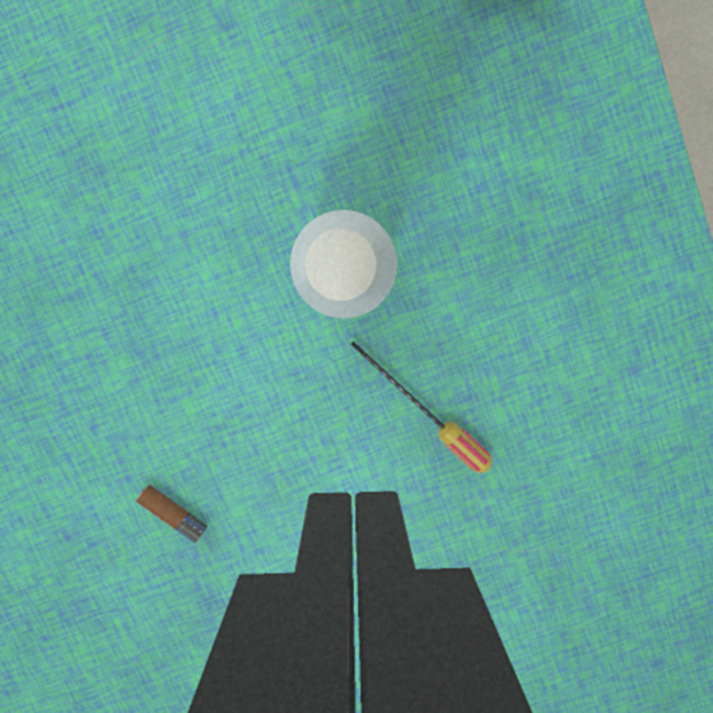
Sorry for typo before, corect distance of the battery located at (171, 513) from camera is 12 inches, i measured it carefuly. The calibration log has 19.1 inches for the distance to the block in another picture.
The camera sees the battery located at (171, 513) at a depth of 12 inches.
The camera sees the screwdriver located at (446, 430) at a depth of 11.6 inches.
